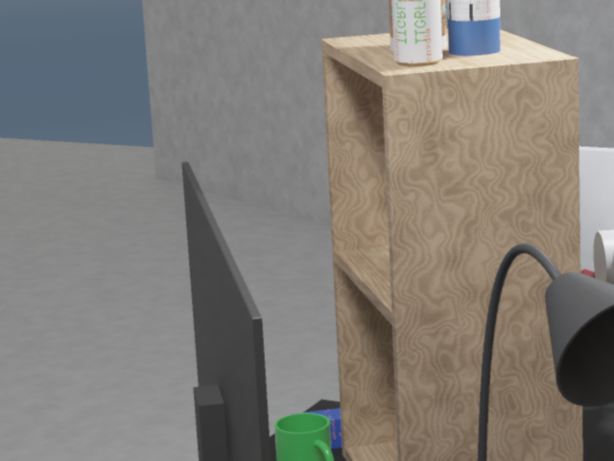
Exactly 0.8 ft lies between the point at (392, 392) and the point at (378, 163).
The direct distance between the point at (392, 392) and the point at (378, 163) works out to 0.8 ft.
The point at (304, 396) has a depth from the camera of 11.4 ft.
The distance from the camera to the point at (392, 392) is 5.6 ft.
